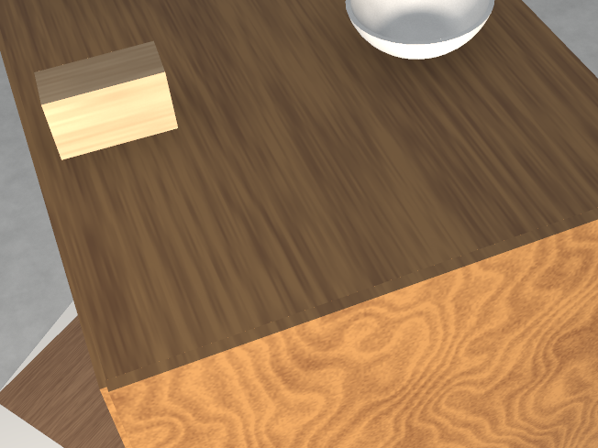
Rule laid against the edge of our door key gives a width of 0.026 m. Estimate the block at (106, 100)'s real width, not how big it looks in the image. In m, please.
0.068
